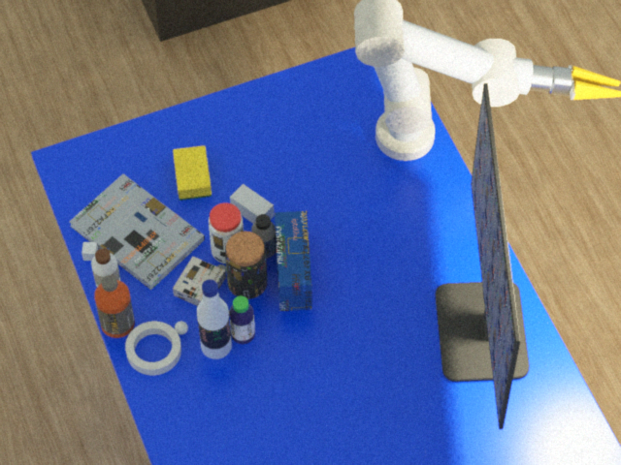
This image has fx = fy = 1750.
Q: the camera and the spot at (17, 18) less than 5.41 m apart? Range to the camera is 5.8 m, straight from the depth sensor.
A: No.
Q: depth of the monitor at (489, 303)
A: It's 3.89 m away.
